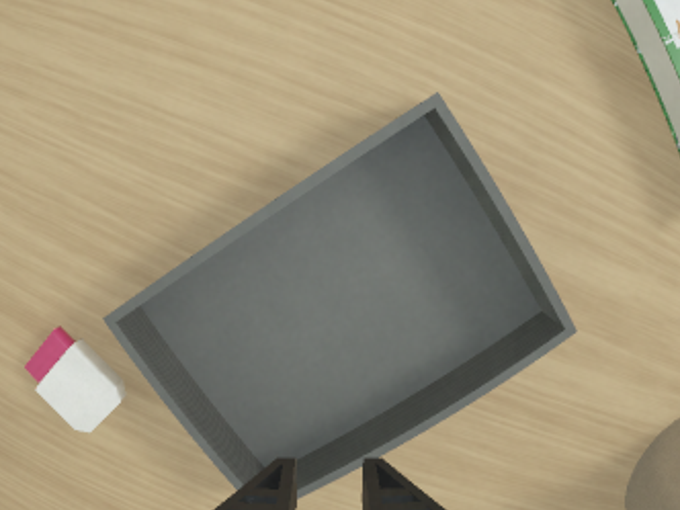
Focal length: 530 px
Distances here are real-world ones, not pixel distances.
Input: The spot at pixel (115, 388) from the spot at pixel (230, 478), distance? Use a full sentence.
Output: In the real scene, the spot at pixel (115, 388) and the spot at pixel (230, 478) are separated by 6.4cm, point to point.
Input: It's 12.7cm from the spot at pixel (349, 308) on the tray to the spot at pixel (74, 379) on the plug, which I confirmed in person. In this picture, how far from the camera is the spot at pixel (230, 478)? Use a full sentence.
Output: In camera coordinates, the spot at pixel (230, 478) has a depth of 19.9cm.
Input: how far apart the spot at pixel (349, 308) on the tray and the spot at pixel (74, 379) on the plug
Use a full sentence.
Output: Measured point to point, the spot at pixel (349, 308) on the tray and the spot at pixel (74, 379) on the plug are 12.7cm apart.
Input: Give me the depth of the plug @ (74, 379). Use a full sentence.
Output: The range from the camera to the plug @ (74, 379) is 21.1cm.
